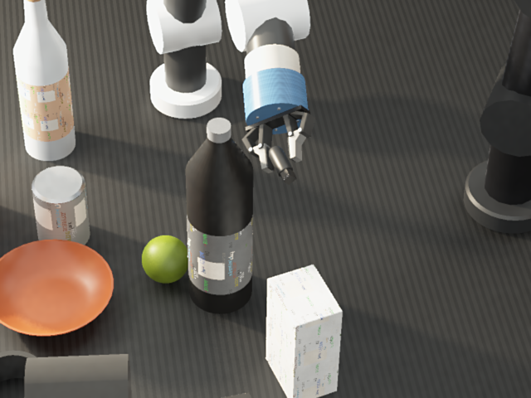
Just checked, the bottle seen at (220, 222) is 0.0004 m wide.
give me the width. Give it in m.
It looks closer to 0.09 m, so I'd double-check that 0.0004 m.
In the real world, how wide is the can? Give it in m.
It's about 0.07 m across.
